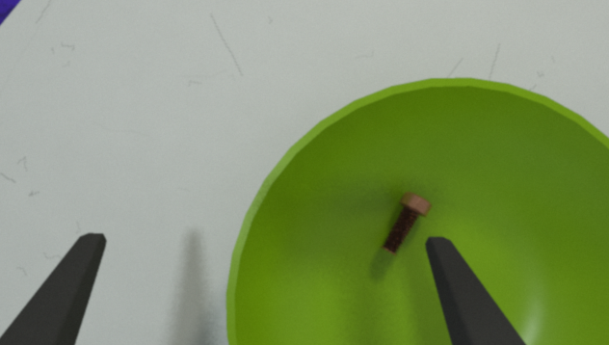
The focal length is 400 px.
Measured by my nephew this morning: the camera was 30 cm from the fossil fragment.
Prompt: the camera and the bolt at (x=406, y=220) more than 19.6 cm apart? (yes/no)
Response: No.

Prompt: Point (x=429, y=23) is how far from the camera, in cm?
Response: 18.6

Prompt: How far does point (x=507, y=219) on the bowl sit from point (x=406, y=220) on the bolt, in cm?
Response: 4.7

